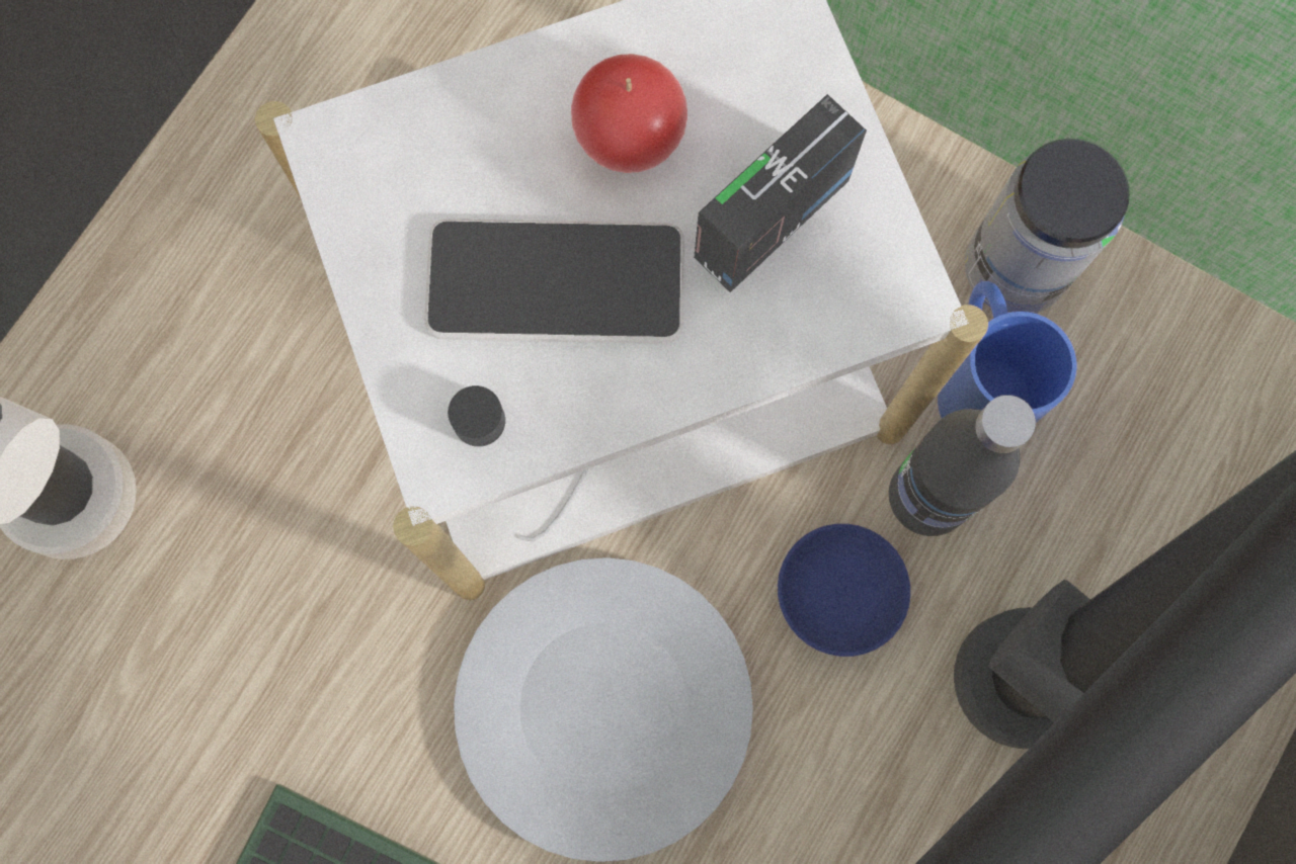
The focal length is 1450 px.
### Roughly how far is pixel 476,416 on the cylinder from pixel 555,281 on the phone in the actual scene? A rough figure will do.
9 centimetres.

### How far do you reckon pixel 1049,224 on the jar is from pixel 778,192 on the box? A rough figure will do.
27 centimetres.

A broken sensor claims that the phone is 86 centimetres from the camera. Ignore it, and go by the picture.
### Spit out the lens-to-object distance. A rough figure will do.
80 centimetres.

